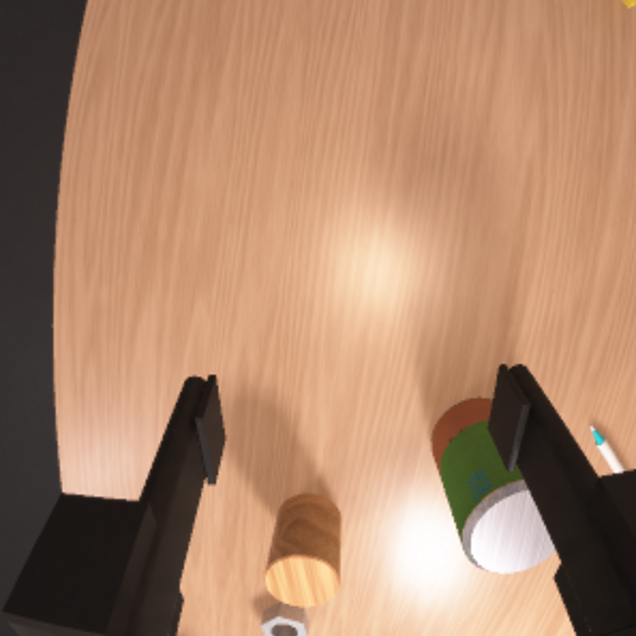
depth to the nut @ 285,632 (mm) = 404
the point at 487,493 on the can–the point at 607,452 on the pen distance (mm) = 180
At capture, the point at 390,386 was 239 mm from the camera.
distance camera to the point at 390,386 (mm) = 239
